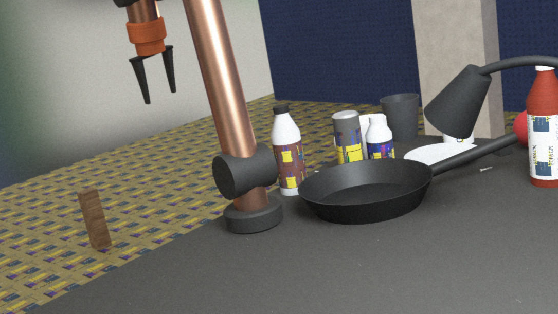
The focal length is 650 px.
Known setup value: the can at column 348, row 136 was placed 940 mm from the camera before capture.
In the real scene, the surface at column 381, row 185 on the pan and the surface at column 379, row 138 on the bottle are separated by 71 mm, point to point.
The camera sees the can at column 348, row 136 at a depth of 940 mm.
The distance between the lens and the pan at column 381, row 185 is 915 mm.
